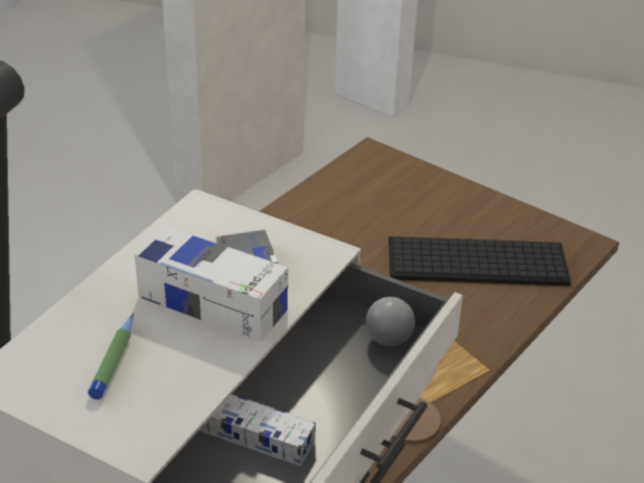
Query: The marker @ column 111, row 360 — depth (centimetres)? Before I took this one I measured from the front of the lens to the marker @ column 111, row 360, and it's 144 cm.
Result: 144 cm
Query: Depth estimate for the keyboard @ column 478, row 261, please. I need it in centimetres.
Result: about 242 cm
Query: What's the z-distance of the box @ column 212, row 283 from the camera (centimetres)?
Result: about 148 cm
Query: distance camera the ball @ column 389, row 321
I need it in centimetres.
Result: about 159 cm
